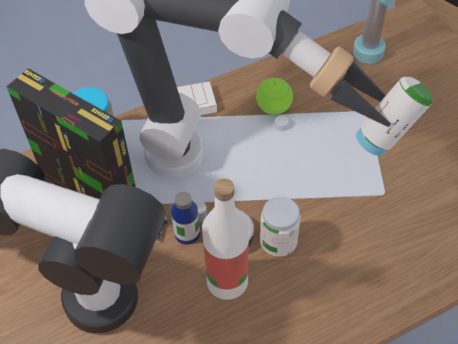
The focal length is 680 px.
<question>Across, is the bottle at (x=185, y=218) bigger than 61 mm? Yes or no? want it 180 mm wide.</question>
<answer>no</answer>
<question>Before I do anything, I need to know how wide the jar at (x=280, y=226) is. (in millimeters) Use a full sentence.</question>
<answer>The width across the jar at (x=280, y=226) works out to 68 mm.</answer>
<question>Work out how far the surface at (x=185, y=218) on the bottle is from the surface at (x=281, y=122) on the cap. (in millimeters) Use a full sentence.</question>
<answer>As the crow flies, the surface at (x=185, y=218) on the bottle to the surface at (x=281, y=122) on the cap is 346 mm.</answer>
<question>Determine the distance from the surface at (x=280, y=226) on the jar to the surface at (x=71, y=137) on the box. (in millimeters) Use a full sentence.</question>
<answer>The distance from the surface at (x=280, y=226) on the jar to the surface at (x=71, y=137) on the box is 390 mm.</answer>
